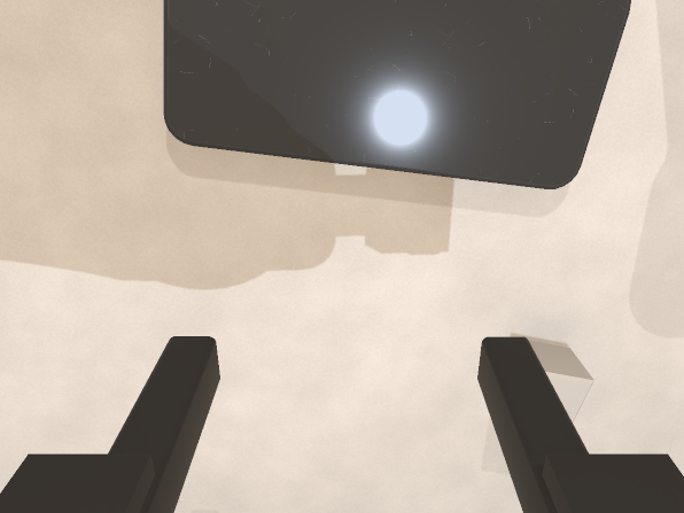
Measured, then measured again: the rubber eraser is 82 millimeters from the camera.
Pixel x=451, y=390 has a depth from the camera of 243 millimeters.
